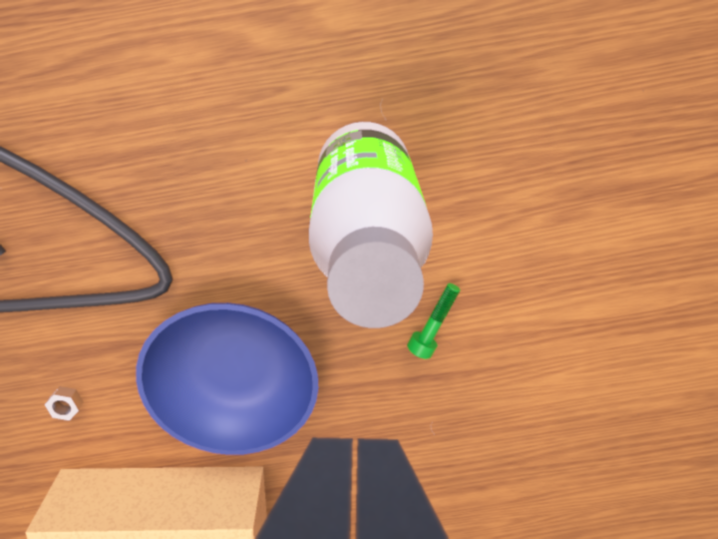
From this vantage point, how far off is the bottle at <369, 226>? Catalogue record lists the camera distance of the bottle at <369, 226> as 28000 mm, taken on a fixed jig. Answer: It looks closer to 210 mm, so I'd double-check that 28000 mm.
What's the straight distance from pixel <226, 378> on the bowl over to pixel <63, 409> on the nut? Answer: My estimate is 98 mm.
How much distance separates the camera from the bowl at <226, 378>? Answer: 365 mm.
